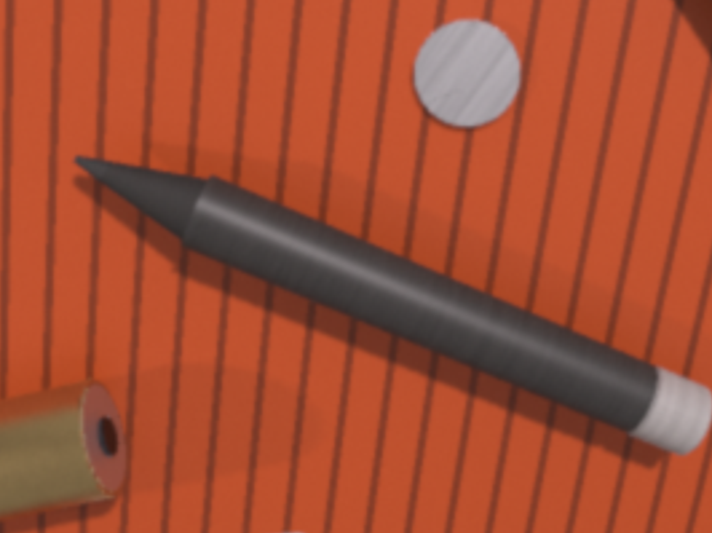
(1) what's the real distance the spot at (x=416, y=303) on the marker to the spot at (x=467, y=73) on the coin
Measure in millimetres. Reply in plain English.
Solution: Looks like 49 millimeters.
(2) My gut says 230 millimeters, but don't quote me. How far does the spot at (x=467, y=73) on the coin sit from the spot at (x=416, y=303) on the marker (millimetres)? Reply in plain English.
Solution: It's about 49 millimeters.
